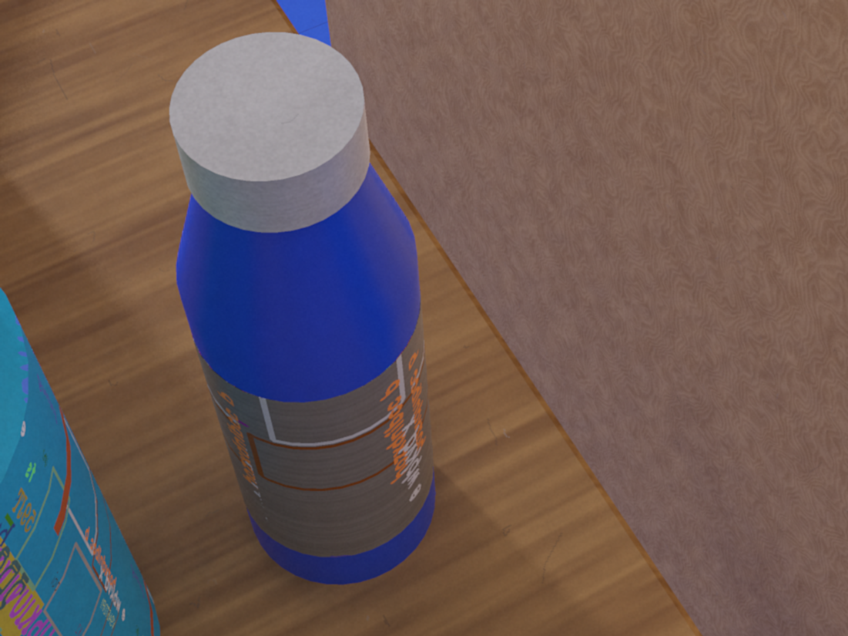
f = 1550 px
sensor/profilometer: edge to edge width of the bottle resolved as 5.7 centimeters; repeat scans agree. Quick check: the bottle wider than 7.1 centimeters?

no

